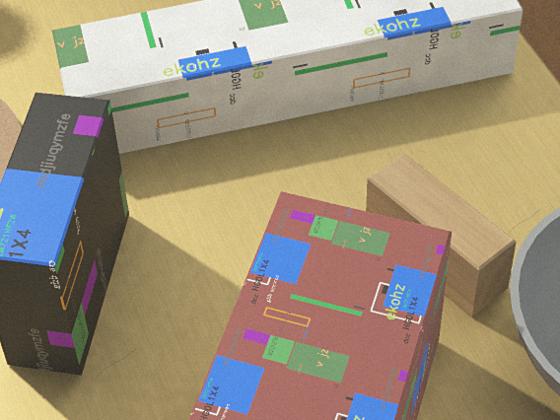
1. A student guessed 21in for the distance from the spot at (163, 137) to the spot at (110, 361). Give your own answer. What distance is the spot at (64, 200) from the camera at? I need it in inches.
18.8
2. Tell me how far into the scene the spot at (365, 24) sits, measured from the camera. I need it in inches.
22.7
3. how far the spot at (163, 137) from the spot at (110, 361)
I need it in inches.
4.4
